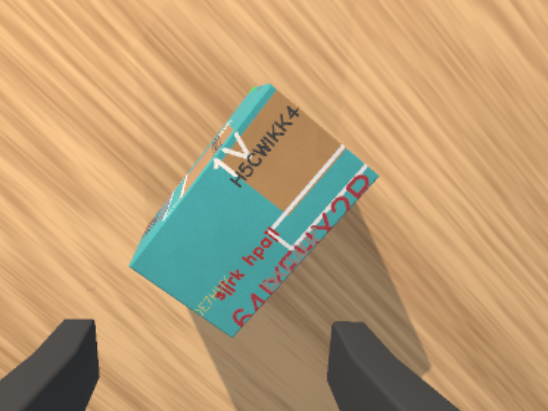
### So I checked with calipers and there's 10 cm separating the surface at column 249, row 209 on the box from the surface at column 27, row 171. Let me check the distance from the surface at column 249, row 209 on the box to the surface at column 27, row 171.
10 cm

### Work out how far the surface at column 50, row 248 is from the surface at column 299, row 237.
approx. 11.1 cm

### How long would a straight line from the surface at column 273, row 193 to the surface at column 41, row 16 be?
approx. 11.1 cm

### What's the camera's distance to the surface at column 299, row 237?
approx. 13.5 cm

